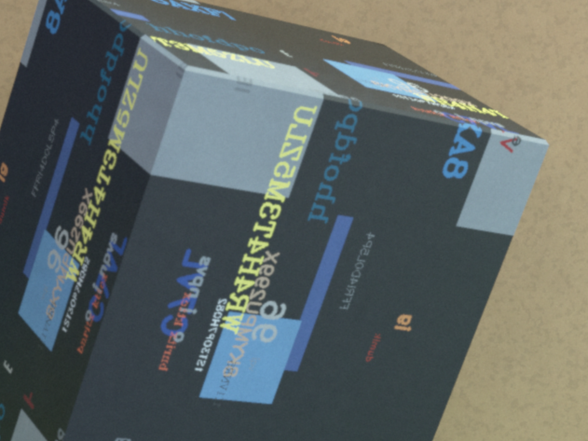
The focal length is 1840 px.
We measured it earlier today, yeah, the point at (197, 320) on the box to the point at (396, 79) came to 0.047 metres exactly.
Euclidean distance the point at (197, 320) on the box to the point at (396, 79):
0.047 metres
